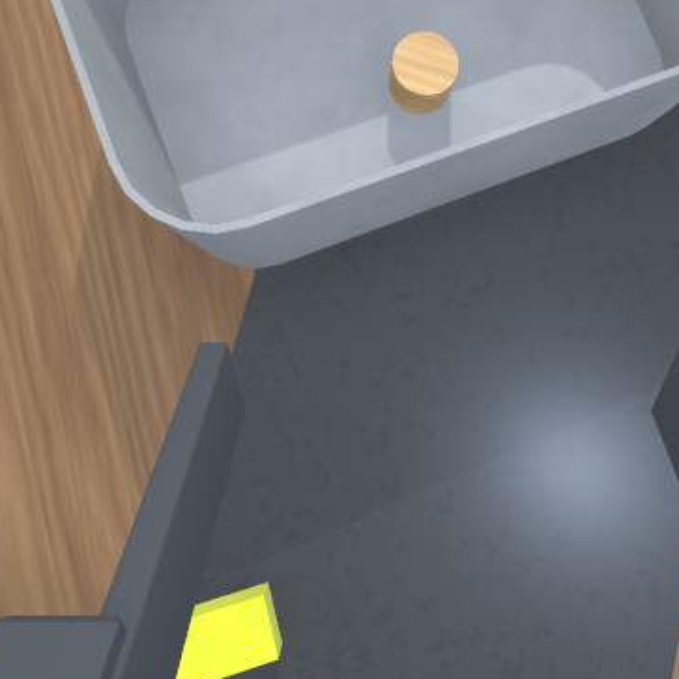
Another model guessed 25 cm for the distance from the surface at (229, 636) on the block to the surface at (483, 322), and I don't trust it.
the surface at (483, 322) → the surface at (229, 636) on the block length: 16.1 cm
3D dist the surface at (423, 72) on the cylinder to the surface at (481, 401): 14.5 cm
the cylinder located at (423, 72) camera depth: 23.6 cm
